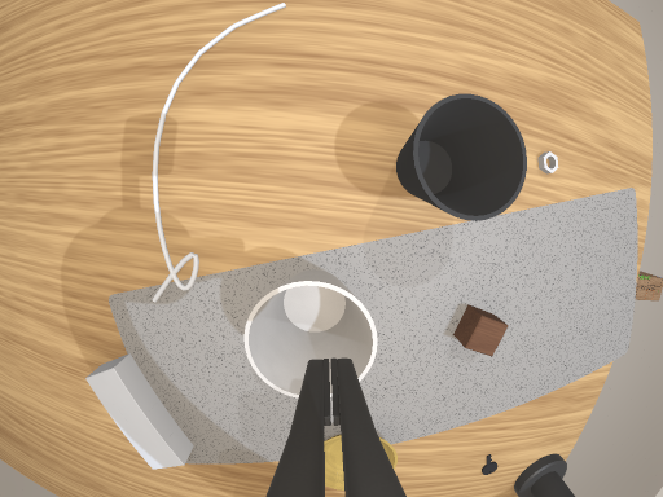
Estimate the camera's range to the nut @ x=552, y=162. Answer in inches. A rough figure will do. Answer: 11 inches
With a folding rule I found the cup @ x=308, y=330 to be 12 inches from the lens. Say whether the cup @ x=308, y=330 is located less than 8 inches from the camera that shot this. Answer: No
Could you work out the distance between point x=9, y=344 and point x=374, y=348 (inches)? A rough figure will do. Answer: 21 inches
